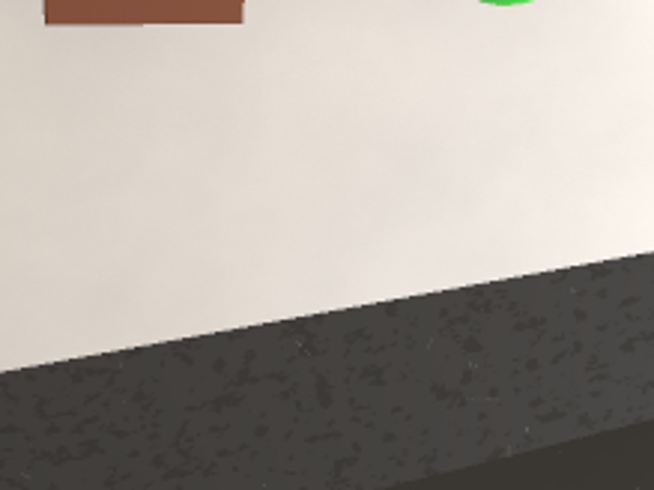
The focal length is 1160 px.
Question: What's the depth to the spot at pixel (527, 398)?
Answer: 452 millimeters

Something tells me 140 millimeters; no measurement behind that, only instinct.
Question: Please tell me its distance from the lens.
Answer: 452 millimeters

